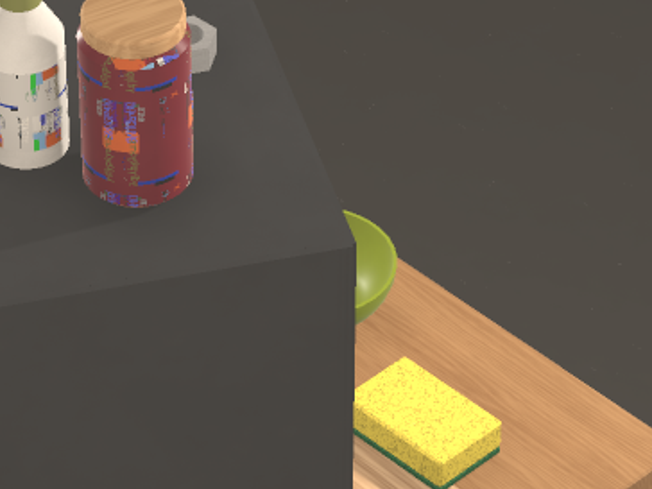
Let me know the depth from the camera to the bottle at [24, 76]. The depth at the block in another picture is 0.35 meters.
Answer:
about 2.52 meters
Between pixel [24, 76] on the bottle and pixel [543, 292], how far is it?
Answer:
about 1.86 meters
